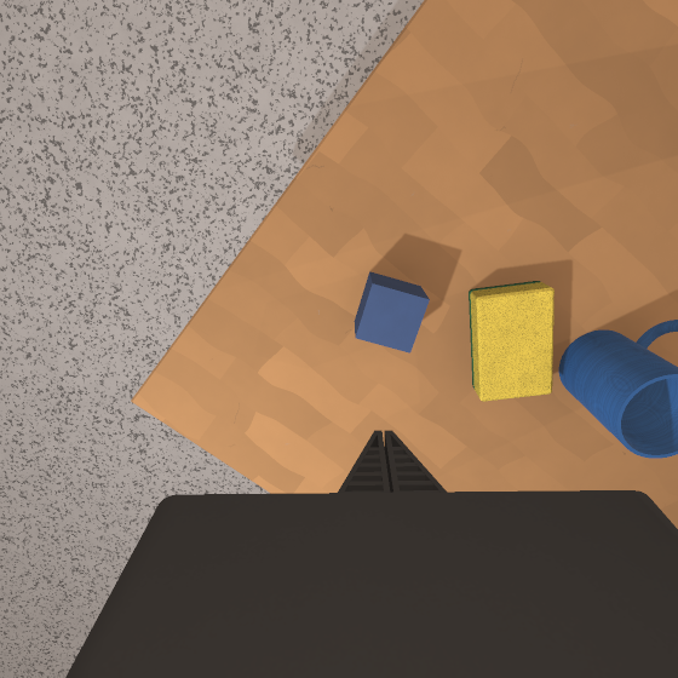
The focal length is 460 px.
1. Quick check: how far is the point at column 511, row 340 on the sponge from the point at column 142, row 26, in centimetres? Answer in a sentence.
From the point at column 511, row 340 on the sponge to the point at column 142, row 26 it is 100.9 centimeters.
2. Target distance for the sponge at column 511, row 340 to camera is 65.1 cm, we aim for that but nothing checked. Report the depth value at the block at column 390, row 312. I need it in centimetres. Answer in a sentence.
The block at column 390, row 312 has a depth from the camera of 37.6 centimeters.
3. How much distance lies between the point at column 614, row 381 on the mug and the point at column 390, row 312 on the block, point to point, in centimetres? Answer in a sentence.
A straight line from the point at column 614, row 381 on the mug to the point at column 390, row 312 on the block would be 18 centimeters long.
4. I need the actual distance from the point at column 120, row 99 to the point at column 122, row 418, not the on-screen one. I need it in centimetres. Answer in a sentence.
The 3D distance between the point at column 120, row 99 and the point at column 122, row 418 comes to 78.1 centimeters.
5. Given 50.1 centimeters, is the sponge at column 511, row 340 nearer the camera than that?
Yes.
